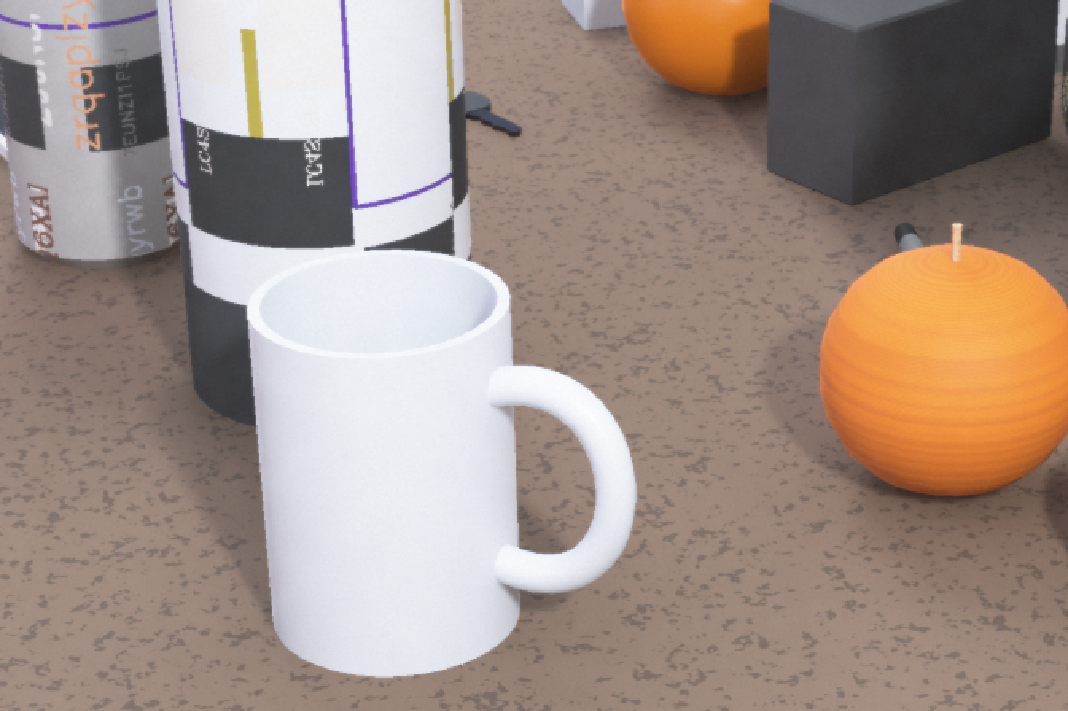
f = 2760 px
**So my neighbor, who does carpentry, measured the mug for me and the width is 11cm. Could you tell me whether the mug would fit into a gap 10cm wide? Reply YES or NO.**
NO

